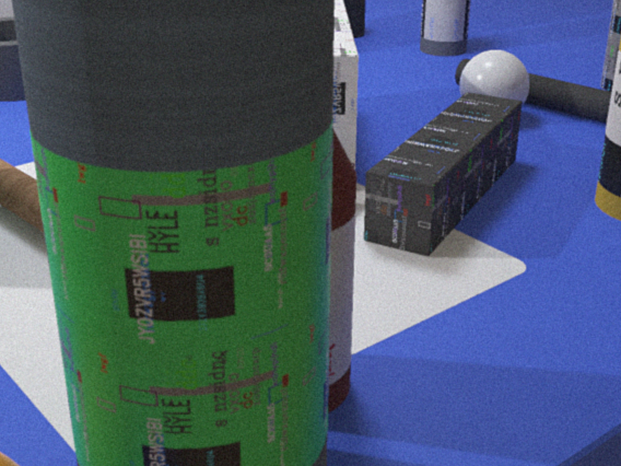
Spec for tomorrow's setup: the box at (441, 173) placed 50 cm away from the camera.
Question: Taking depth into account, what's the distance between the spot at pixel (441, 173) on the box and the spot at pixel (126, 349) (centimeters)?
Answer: 29 cm.

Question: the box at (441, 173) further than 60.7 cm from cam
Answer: No.

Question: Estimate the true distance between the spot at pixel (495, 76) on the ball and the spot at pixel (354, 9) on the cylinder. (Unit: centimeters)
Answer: 28.7 cm.

